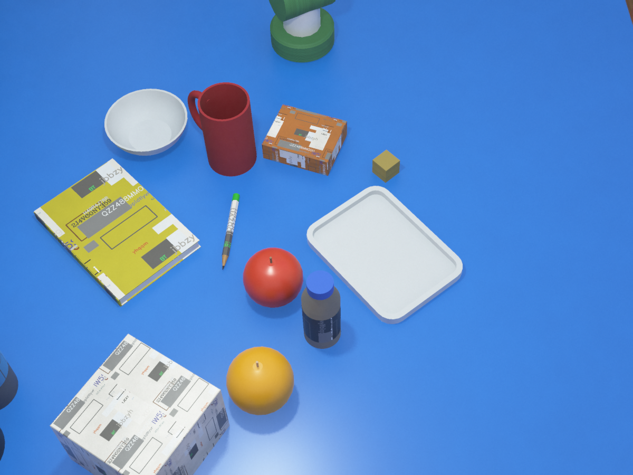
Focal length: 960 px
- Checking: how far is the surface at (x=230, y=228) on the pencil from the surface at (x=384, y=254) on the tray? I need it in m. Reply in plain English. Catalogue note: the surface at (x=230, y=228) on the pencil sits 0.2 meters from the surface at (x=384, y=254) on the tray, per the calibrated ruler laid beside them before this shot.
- It comes to 0.2m.
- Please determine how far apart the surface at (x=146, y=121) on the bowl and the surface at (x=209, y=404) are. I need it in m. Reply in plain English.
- Straight line: 0.495m.
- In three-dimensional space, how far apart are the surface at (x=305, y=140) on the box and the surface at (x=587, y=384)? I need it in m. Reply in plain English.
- Straight line: 0.477m.
